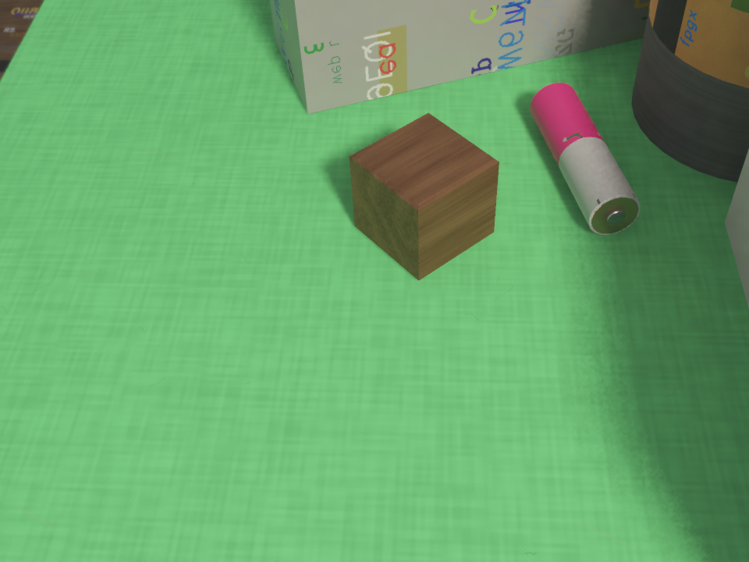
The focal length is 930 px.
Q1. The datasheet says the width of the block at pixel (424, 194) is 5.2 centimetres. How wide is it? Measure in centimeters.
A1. The stated value is 5.2 centimetres.

